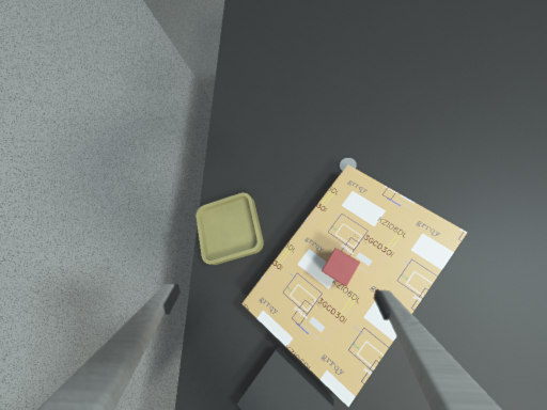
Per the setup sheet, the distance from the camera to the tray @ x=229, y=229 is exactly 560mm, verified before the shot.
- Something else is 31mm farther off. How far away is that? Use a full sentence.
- Going by the figure you gave, it's 591mm.
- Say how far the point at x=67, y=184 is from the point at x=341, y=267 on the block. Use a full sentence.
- The vector from the point at x=341, y=267 on the block to the point at x=67, y=184 has a length of 693mm.
